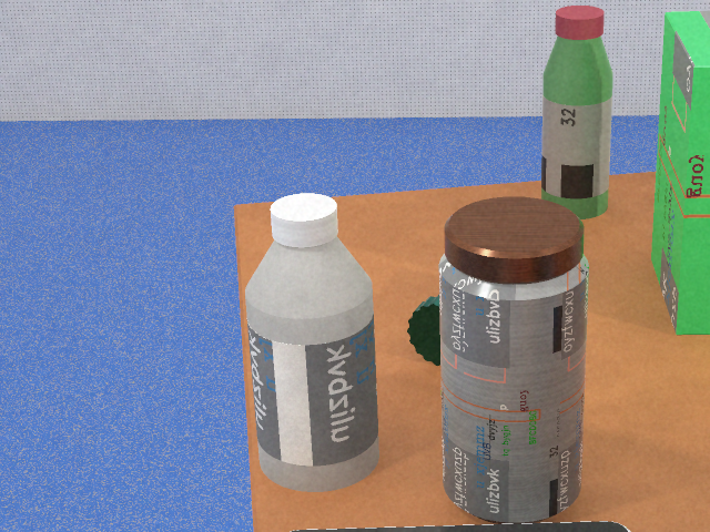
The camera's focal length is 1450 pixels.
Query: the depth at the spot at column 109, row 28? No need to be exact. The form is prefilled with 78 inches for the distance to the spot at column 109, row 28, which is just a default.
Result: 131 inches.
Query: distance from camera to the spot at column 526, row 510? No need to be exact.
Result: 26 inches.
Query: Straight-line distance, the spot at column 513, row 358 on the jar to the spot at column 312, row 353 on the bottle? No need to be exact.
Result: 4 inches.
